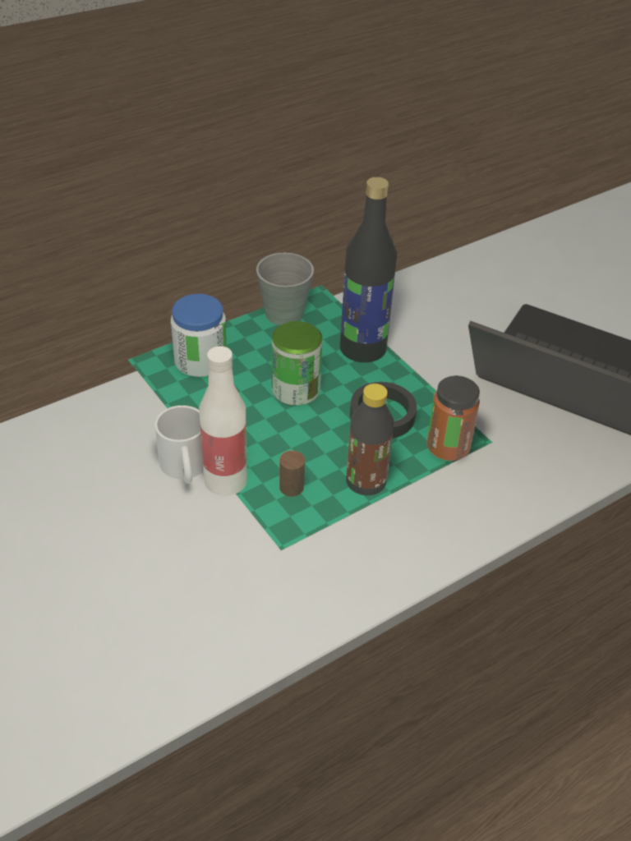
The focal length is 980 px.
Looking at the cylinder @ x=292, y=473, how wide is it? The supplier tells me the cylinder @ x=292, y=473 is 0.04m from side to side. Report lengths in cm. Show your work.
Actual size = 4.0 cm (given)
Answer: 4.0 cm
